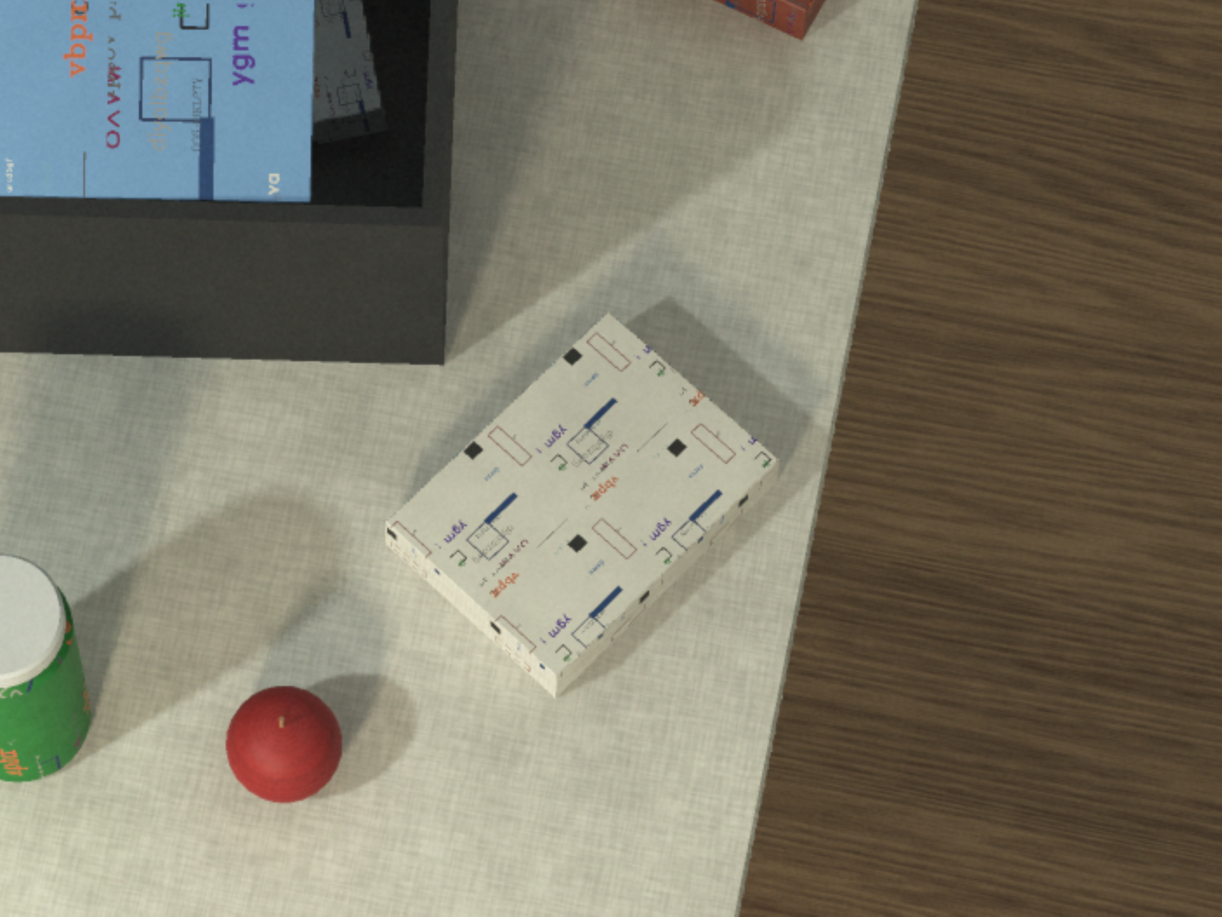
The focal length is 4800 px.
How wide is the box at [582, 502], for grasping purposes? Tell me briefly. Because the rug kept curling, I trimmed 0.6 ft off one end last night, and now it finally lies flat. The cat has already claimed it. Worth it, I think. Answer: Around 0.6 ft, I'd say.
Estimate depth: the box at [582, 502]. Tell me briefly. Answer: Approximately 8.3 ft.
